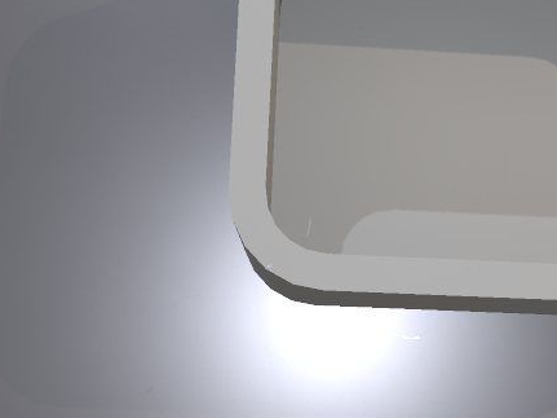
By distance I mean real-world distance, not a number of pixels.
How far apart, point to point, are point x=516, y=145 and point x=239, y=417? approximately 98 millimeters
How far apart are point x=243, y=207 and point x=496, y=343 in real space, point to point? approximately 82 millimeters
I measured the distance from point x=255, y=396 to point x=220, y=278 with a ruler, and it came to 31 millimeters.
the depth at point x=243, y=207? approximately 168 millimeters
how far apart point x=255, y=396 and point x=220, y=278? 31 millimeters
